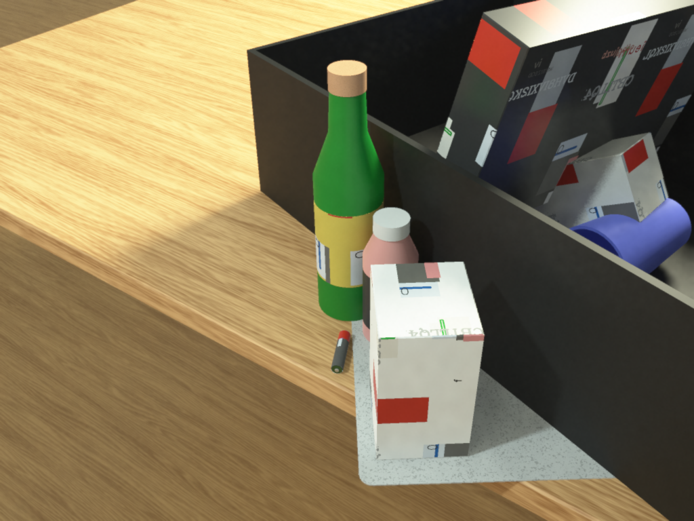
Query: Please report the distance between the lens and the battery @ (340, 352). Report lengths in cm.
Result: 62.4 centimetres
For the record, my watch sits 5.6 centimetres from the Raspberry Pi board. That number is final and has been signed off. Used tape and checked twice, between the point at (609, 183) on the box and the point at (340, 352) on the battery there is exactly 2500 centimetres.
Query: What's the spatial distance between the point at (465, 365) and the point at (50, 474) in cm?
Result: 126.6 centimetres
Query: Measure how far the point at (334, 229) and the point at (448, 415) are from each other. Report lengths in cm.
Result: 18.5 centimetres
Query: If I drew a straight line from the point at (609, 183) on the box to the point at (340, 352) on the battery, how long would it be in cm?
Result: It looks closer to 28.9 centimetres, so I'd double-check that 2500 centimetres.
